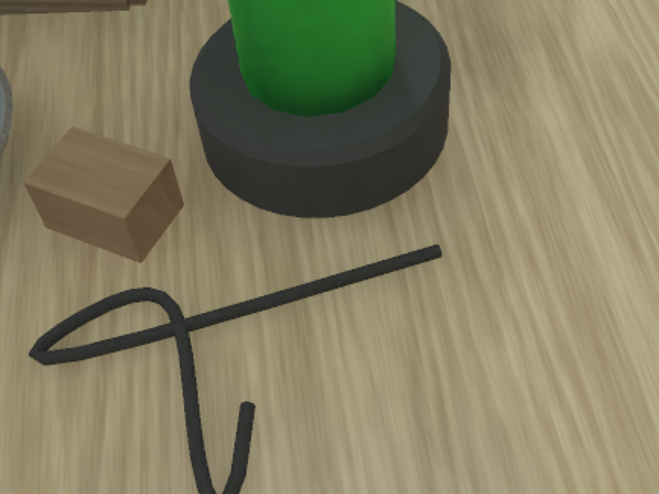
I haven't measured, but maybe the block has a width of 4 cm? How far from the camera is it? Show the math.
Physical size ≈ 5.2 cm
Edges: (38, 167), (174, 217)
Size in the image = √((174 − 38)² + (217 − 167)²) = 145 px
Focal length ≈ 930 px
Depth = focal length × physical size / size in the image = 930 × 5.2 / 145 = 33.4 cm
